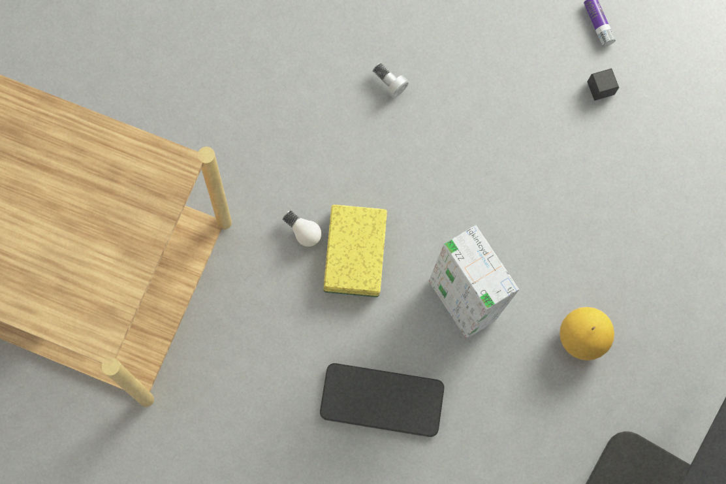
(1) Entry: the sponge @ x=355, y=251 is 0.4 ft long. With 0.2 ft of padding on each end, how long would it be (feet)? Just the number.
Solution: 0.8
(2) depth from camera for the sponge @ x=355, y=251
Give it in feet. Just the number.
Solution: 5.3
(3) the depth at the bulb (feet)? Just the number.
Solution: 5.3
